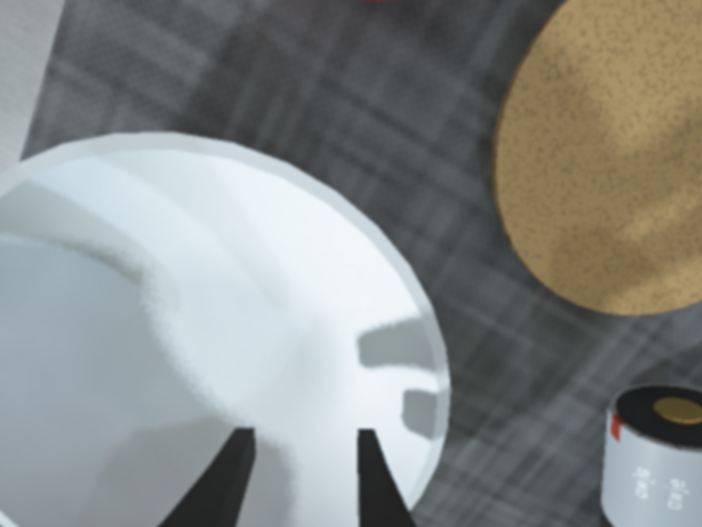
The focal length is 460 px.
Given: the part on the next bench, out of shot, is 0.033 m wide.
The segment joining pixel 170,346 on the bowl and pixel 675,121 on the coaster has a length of 0.138 m.
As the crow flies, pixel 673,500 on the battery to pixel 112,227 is 0.153 m.
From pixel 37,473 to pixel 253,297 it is 0.074 m.
